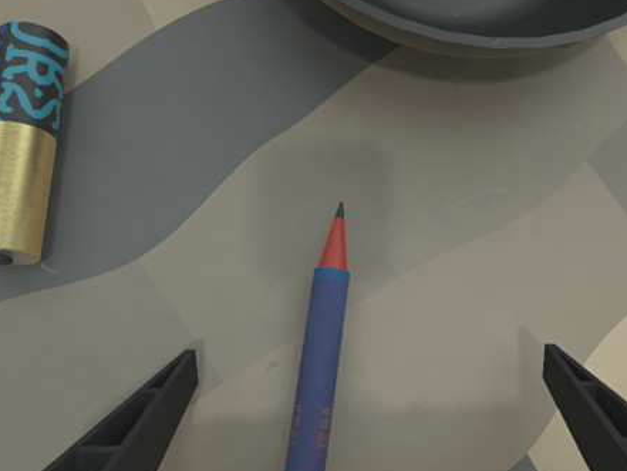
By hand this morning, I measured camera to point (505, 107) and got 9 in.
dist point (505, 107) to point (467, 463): 5.4 in
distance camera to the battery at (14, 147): 7.7 in
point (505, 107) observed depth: 9 in
